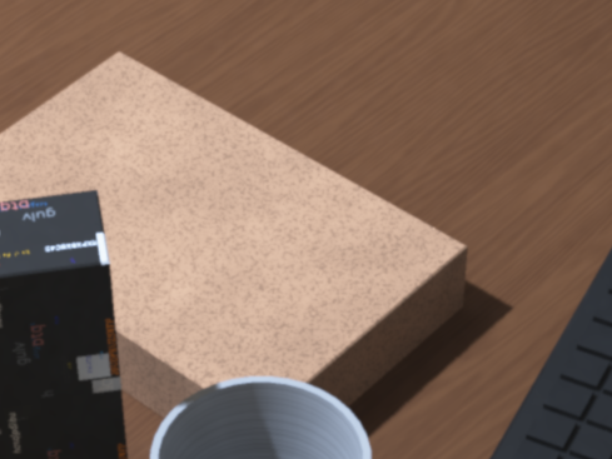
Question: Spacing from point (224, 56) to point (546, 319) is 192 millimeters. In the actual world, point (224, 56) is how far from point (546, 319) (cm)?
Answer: 19.2 cm.

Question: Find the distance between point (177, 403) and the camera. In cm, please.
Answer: 70 cm.

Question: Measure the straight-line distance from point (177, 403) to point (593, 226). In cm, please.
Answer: 18.2 cm.

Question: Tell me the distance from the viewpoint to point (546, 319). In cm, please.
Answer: 74.8 cm.

